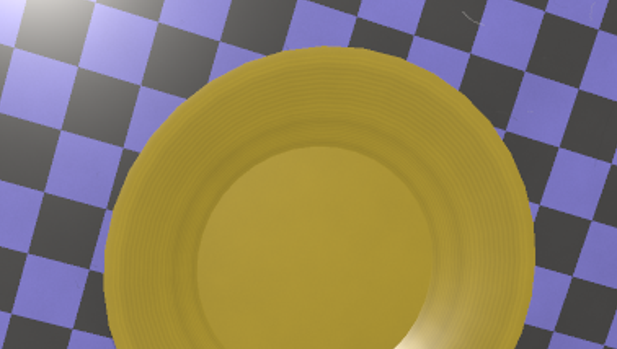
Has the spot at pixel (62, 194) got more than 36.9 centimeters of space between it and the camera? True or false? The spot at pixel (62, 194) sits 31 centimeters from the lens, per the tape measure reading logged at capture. False
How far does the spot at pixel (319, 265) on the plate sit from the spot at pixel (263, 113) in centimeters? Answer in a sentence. The distance from the spot at pixel (319, 265) on the plate to the spot at pixel (263, 113) is 6.8 centimeters.
